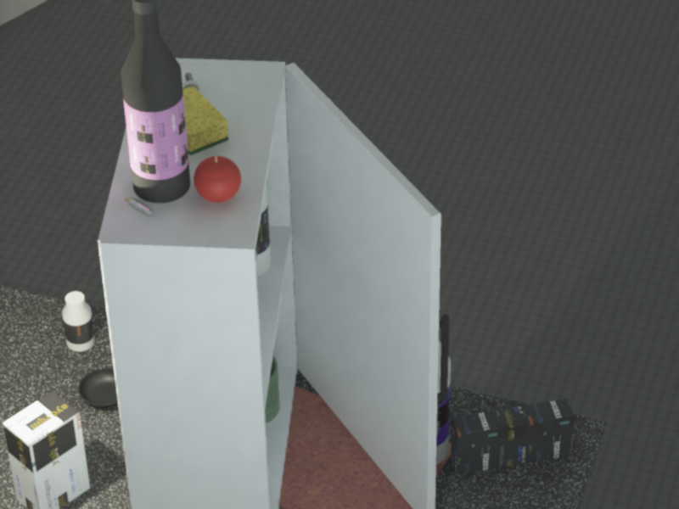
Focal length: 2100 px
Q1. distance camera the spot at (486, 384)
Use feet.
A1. 15

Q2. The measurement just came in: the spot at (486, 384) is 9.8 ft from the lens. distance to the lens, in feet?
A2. 9.8

